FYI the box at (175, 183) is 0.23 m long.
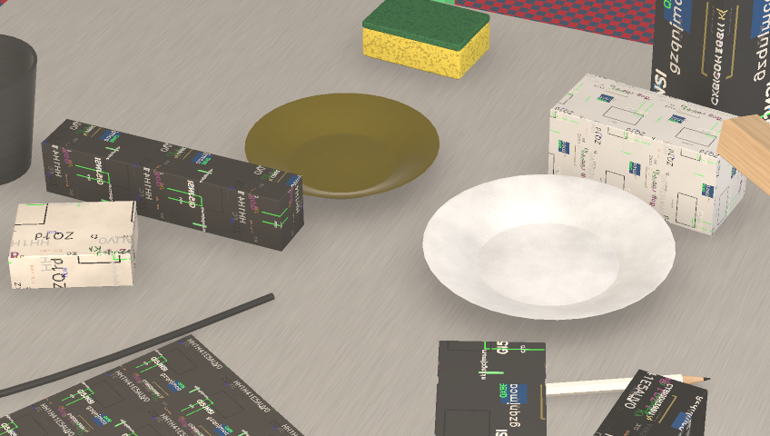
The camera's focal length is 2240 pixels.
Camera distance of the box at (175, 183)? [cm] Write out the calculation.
True size ≈ 23.0 cm (your figure)
Endpoints: (42, 151), (303, 216)
Apparent size = sqrt((303 - 42)^2 + (216 - 151)^2) = 269 px
Distance from the camera = focal length * true size / apparent size = 2240 * 23.0 / 269 = 191.5 cm
